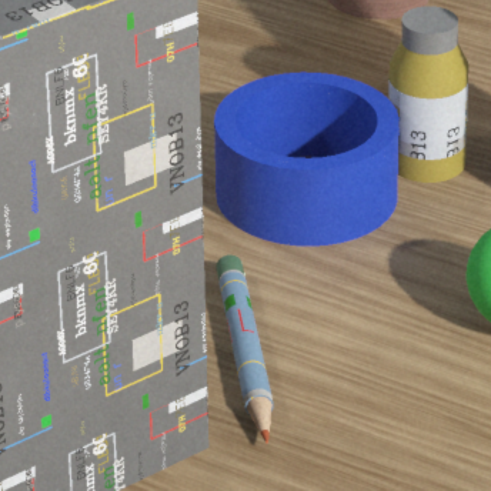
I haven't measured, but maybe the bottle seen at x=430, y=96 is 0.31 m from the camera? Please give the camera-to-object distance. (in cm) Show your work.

Physical size ≈ 9.7 cm
Endpoints: (428, 6), (428, 181)
Apparent size = 181 − 6 = 175 px
Focal length ≈ 2480 px
Distance = focal length × physical size ÷ apparent size = 2480 × 9.7 ÷ 175 = 137.5 cm
